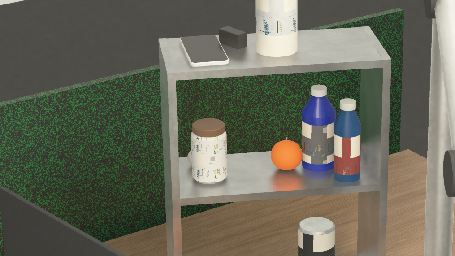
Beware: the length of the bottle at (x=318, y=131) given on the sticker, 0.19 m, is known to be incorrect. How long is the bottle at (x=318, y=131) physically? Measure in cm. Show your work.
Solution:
Depth ≈ 269.5 cm
Edge pixels: (318, 84), (318, 171)
Size in the image = 171 − 84 = 87 px
Focal length ≈ 1430 px
Actual size = depth × size in the image ÷ focal length = 269.5 × 87 ÷ 1430 = 16.4 cm
